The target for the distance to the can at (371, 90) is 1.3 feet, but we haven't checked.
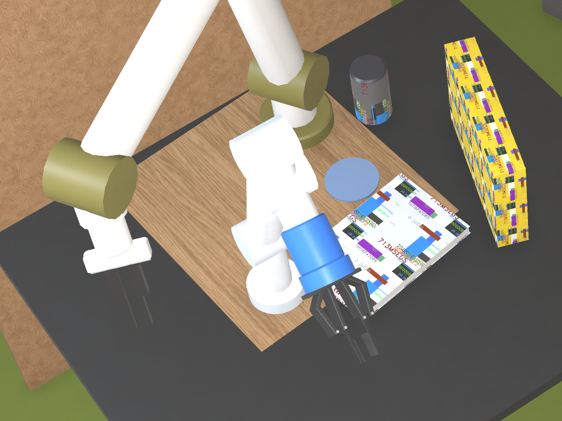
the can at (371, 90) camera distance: 10.4 feet.
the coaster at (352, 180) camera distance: 10.5 feet.
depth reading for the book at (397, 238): 10.1 feet.
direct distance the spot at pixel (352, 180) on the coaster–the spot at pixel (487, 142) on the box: 1.1 feet.
